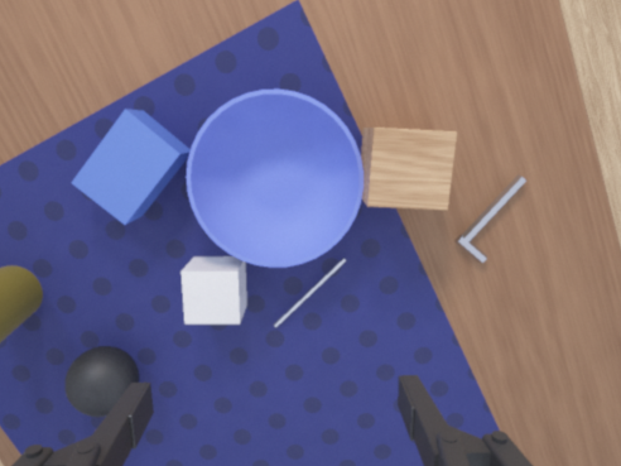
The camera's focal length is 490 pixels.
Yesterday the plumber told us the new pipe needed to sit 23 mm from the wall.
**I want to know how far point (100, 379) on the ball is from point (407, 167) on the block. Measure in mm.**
Approximately 280 mm.

